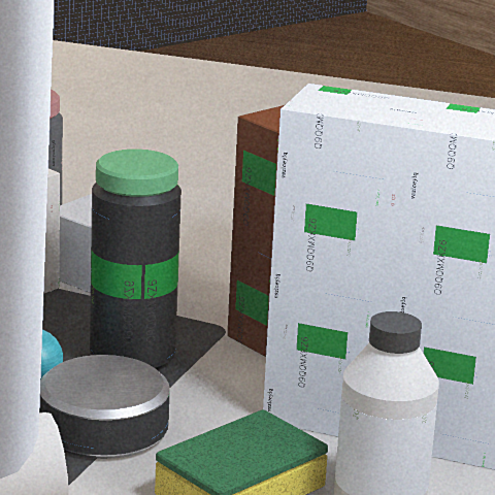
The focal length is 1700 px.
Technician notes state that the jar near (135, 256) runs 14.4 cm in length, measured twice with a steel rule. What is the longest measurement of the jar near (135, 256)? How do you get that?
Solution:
True size ~ 14.4 cm, as given
No estimate is needed, so the answer is 14.4 cm.
